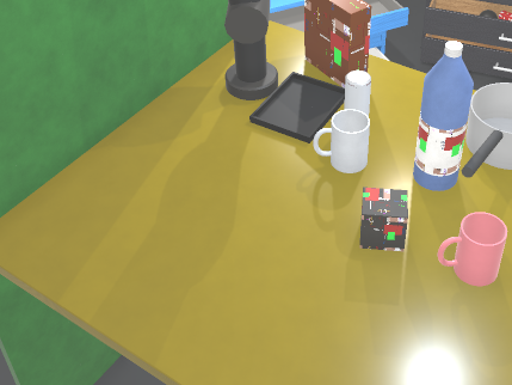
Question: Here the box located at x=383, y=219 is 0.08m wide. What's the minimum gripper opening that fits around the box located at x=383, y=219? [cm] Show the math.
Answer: Physical size ≈ 8.0 cm (your figure)
There's nothing to calculate: the width is 8.0 cm.
